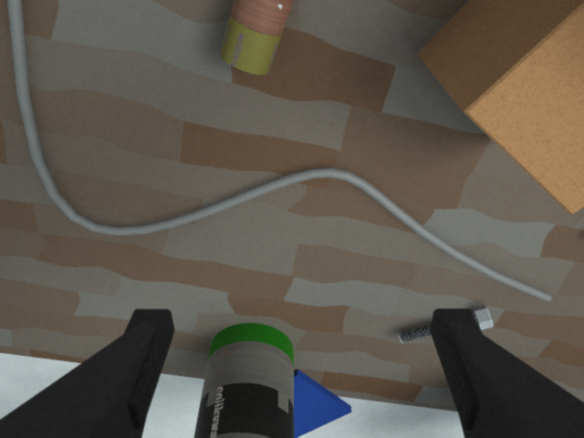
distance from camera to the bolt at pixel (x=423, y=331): 284 mm
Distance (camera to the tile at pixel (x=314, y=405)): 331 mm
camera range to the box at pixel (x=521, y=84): 131 mm
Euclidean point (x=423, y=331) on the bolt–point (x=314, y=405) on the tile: 108 mm
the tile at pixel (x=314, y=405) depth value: 331 mm
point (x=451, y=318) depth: 103 mm
